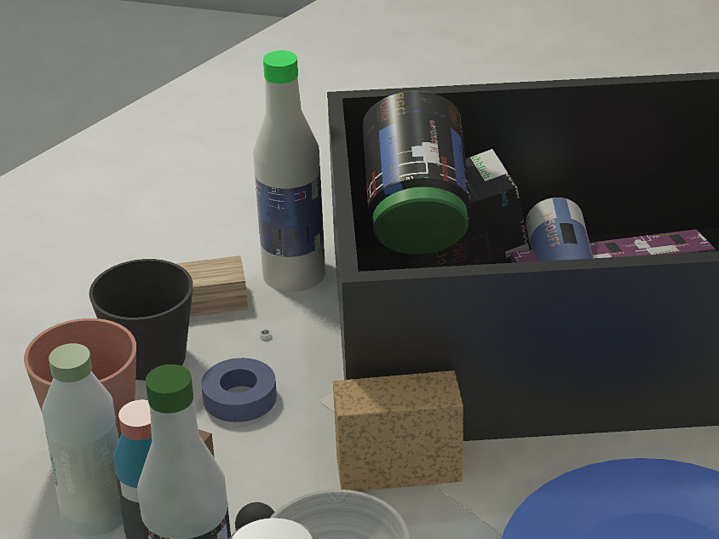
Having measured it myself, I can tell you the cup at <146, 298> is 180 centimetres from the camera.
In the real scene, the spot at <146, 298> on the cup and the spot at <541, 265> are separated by 47.2 centimetres, point to point.
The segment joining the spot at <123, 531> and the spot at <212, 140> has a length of 72.3 centimetres.
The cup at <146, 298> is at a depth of 180 centimetres.
